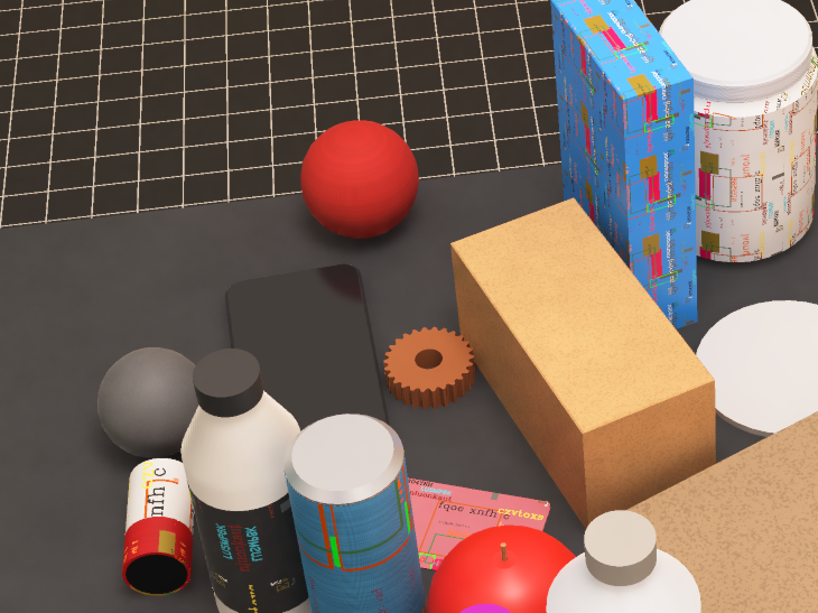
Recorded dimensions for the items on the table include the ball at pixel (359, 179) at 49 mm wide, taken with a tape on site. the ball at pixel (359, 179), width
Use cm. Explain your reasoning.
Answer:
Real size ≈ 4.9 cm, as given
So the width is 4.9 cm.
